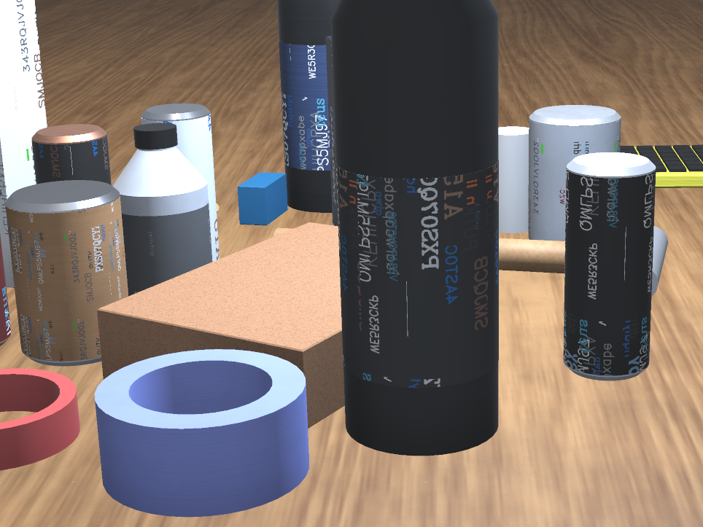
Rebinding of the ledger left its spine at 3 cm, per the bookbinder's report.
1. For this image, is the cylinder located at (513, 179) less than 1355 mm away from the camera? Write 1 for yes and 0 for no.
1
